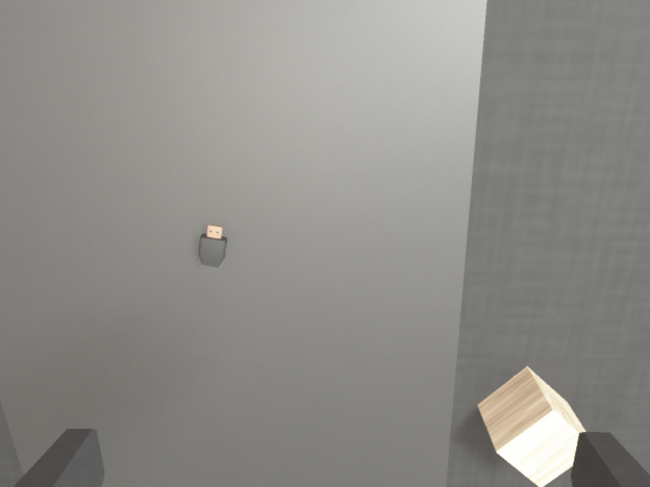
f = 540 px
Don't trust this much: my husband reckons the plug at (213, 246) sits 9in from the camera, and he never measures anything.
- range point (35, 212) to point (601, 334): 13in
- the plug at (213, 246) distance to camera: 12in
